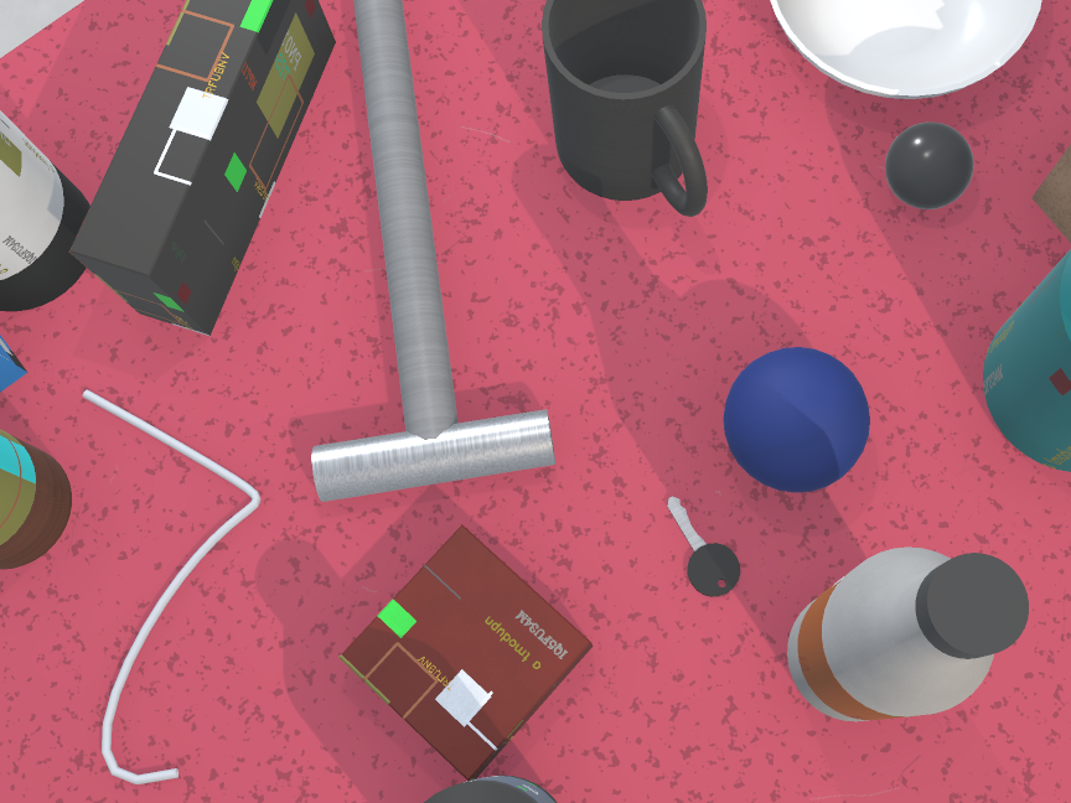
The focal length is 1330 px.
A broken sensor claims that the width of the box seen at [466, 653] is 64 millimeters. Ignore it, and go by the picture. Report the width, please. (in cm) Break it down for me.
Depth: about 58.6 cm
Opposite edges: (400, 591), (532, 714)
Size in the image = sqrt((532 - 400)^2 + (714 - 591)^2) = 180 px
Real size = depth * size in the image / focal length = 58.6 * 180 / 1330 = 7.9 cm
